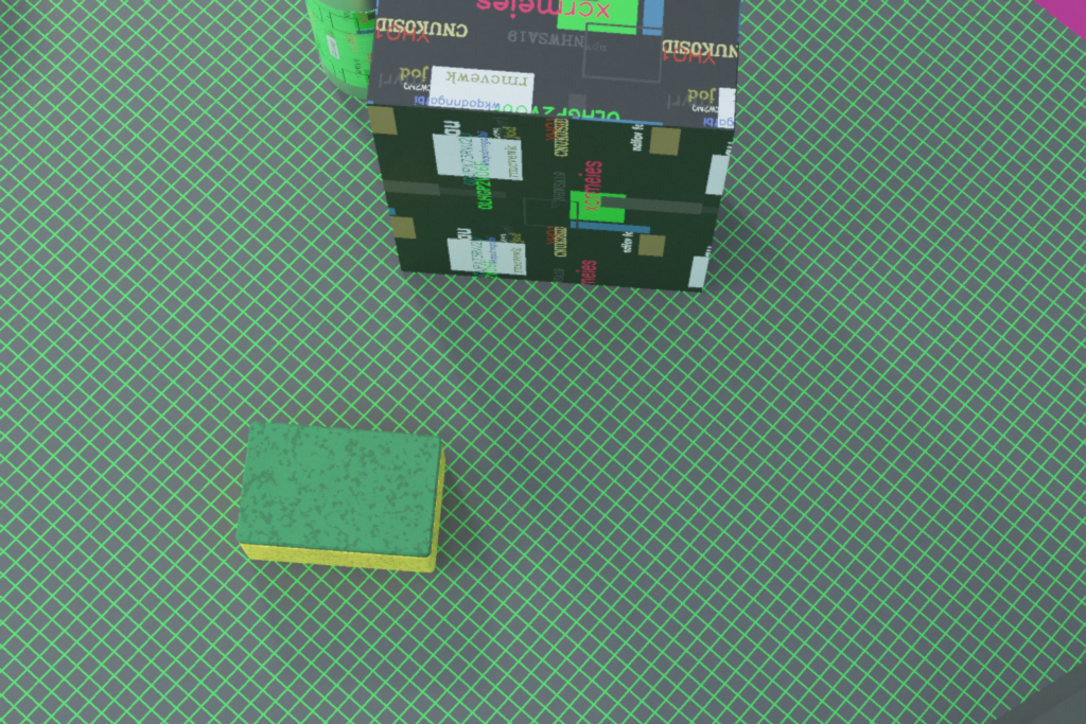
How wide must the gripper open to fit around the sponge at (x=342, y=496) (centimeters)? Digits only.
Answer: 6.8
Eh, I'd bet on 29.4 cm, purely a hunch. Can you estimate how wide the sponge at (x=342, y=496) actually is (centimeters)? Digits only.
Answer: 6.8
